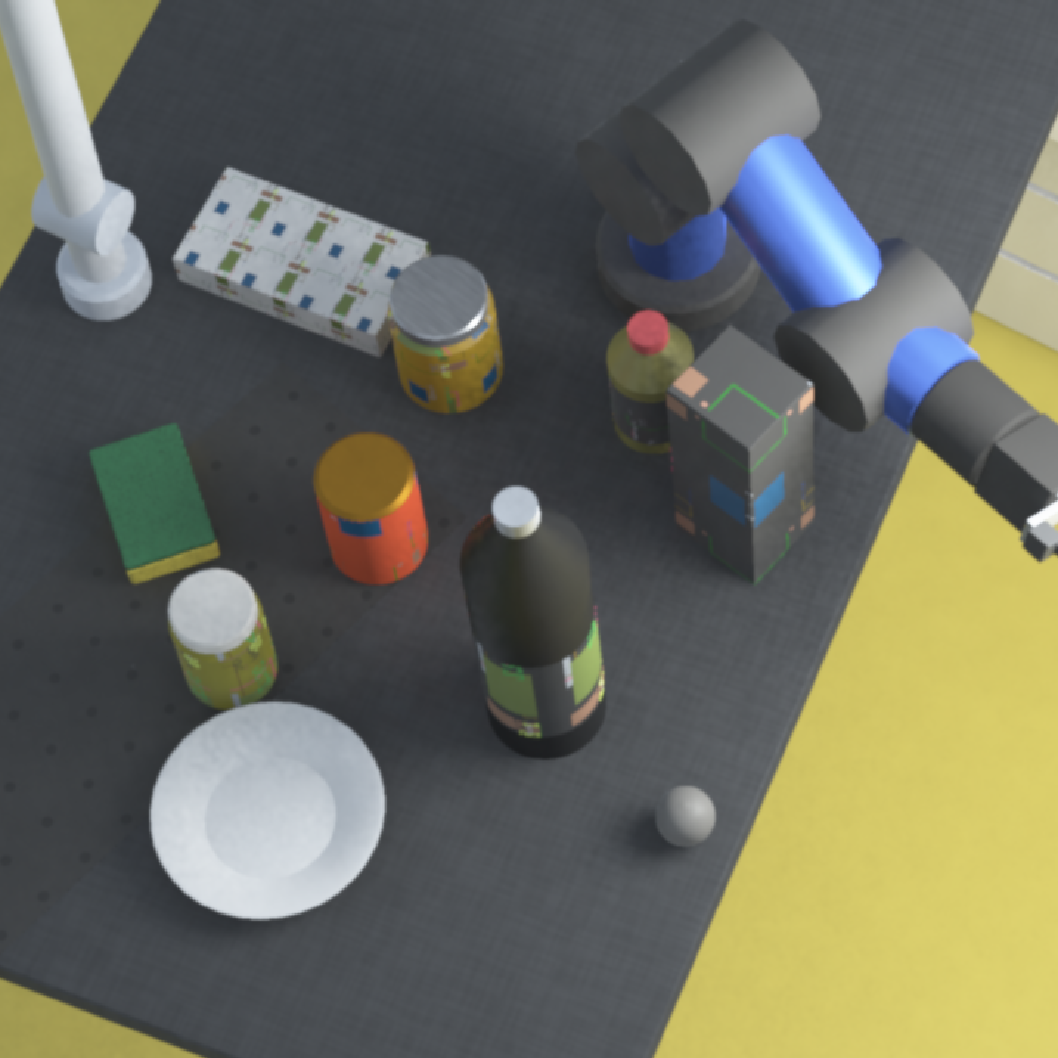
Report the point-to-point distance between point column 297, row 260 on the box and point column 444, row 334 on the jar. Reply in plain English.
Measured in 3D, the distance from point column 297, row 260 on the box to point column 444, row 334 on the jar is 0.19 m.
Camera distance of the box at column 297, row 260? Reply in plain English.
The box at column 297, row 260 has a depth from the camera of 2.89 m.
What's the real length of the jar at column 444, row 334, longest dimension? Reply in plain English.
The span of the jar at column 444, row 334 along its longest direction is 0.12 m.
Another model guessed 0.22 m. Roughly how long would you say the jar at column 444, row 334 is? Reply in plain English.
Along its longest axis, the jar at column 444, row 334 measures 0.12 m.
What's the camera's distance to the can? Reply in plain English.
Measured from the camera, the can is 2.7 m away.
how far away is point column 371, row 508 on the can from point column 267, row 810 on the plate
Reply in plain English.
The 3D distance between point column 267, row 810 on the plate and point column 371, row 508 on the can comes to 0.23 m.
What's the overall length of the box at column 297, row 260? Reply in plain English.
The true length of the box at column 297, row 260, not its pixel size, is 0.17 m.
